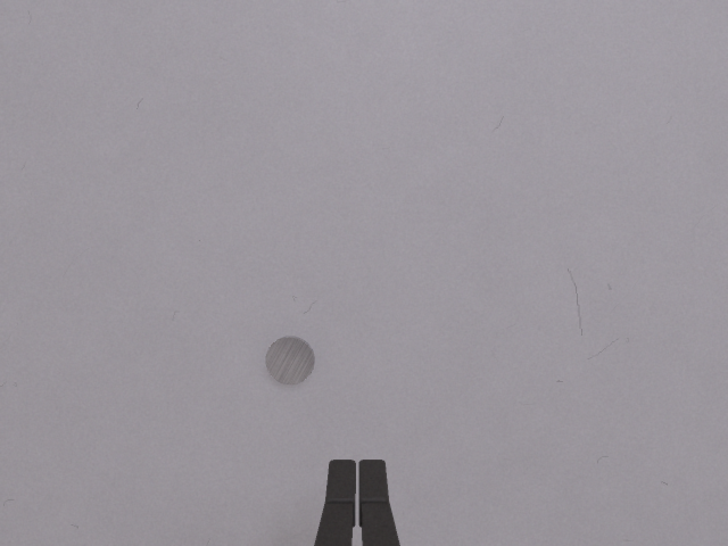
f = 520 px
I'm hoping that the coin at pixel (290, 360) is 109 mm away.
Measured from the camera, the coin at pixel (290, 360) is 208 mm away.
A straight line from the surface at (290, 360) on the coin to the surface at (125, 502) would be 93 mm long.
